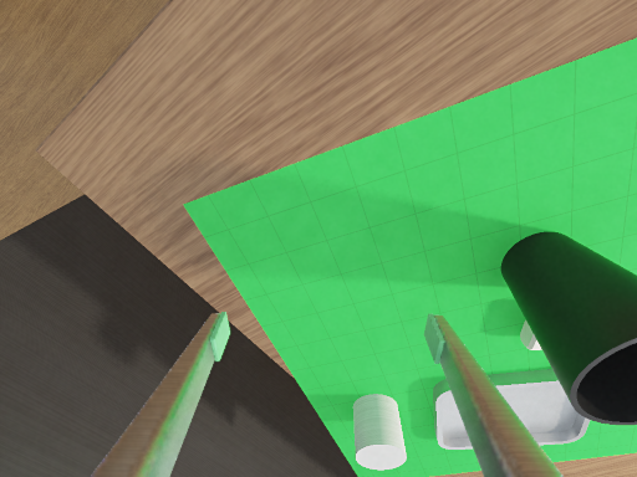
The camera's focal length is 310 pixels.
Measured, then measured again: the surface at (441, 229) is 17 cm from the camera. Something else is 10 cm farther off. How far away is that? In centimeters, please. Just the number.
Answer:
27
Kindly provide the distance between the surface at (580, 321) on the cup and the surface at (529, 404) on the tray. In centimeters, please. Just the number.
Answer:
17
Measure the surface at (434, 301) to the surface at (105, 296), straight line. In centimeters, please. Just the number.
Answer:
37
